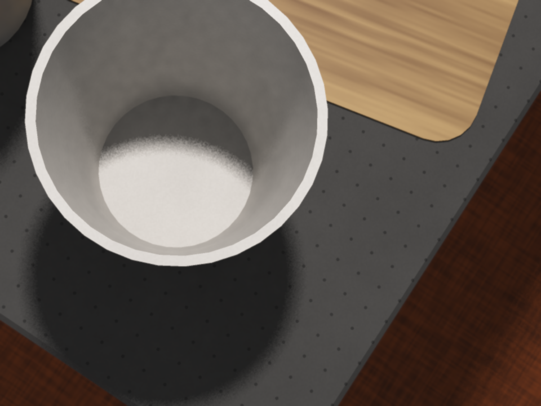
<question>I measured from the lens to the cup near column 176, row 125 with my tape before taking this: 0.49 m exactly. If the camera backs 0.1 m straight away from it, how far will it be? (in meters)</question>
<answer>0.59 m</answer>
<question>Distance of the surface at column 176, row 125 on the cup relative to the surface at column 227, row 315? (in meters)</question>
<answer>0.071 m</answer>
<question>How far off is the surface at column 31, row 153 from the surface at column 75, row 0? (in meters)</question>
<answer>0.124 m</answer>
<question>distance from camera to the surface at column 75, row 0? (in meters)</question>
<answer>0.497 m</answer>
